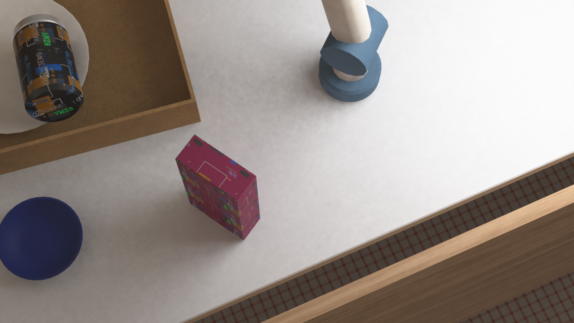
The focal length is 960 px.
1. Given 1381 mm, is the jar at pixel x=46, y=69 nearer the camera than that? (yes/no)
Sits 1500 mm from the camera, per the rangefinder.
No
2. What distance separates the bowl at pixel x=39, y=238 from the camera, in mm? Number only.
1537
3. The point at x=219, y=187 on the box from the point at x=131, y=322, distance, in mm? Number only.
308
